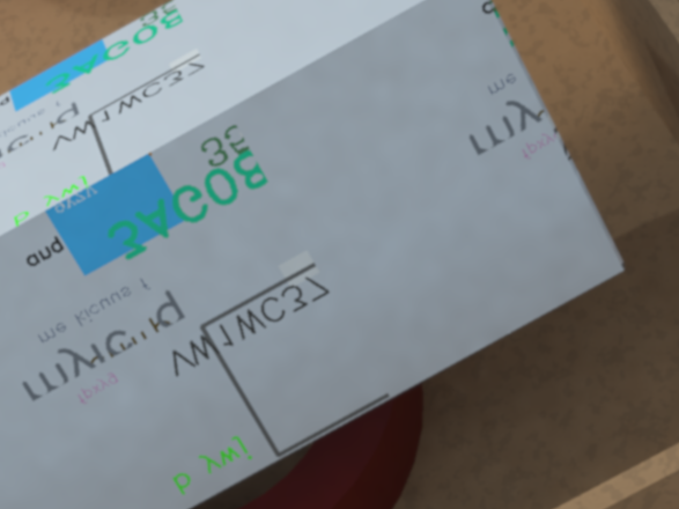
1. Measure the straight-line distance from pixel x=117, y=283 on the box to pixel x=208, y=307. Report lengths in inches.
0.8 in.
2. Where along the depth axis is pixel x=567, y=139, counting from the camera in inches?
26.3 in.
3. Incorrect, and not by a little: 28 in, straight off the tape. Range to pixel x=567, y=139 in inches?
28 in.
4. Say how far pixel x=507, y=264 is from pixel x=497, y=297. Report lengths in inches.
0.3 in.
